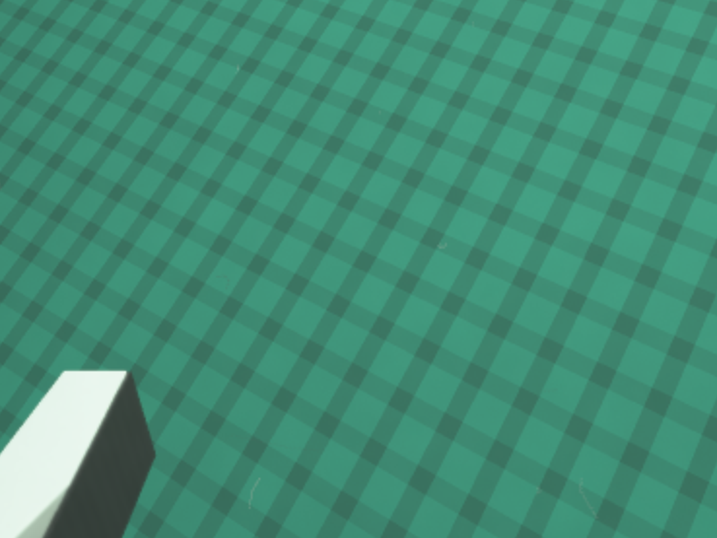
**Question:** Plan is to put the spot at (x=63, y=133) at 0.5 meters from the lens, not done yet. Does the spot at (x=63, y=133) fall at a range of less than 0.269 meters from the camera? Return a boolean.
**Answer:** False

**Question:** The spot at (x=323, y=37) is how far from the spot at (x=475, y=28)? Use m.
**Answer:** ~0.069 meters.

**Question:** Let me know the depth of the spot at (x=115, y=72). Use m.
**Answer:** ~0.365 meters.

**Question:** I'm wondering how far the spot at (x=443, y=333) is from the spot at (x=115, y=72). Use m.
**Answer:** ~0.204 meters.

